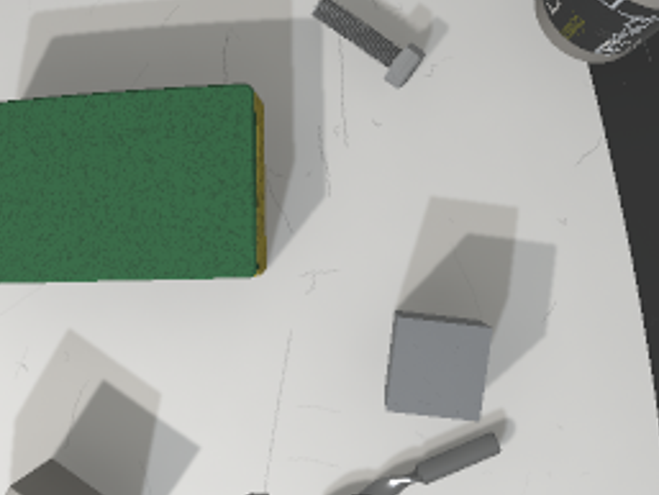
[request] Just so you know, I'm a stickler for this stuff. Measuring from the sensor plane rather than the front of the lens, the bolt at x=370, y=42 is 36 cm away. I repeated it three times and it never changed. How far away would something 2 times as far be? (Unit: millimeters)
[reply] 720
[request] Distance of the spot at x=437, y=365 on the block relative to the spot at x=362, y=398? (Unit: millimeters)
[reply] 54
